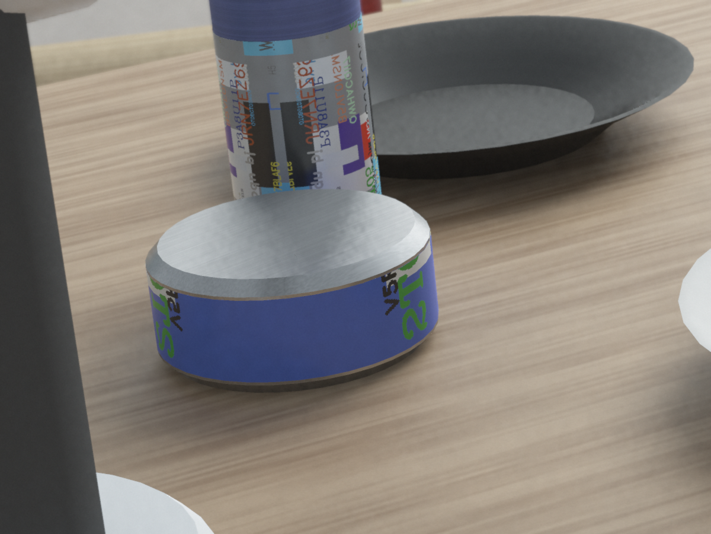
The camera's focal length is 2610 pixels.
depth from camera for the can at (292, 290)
73.6 centimetres

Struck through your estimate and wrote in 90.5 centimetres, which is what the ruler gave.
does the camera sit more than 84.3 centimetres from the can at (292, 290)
Yes

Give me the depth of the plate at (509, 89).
122.4 centimetres

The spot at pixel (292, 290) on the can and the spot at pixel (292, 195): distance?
9.2 centimetres

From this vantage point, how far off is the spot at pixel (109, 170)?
118.9 centimetres

